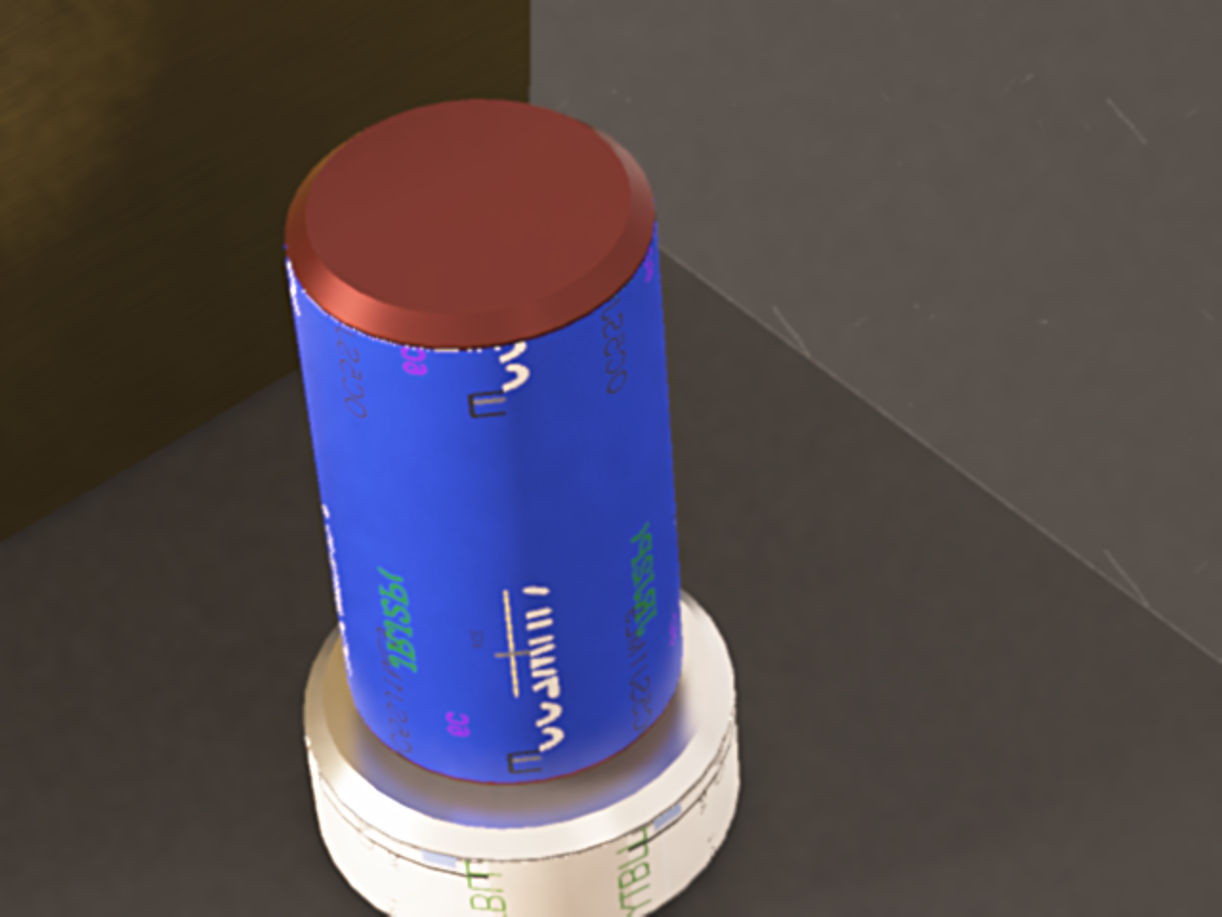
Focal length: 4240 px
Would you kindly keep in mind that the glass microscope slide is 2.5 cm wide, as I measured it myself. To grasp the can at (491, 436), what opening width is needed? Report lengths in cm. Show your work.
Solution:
Depth: about 77.6 cm
Edges: (318, 458), (668, 426)
Size in pixels = sqrt((668 - 318)^2 + (458 - 426)^2) = 351 px
Actual size = depth * size in pixels / focal length = 77.6 * 351 / 4240 = 6.4 cm
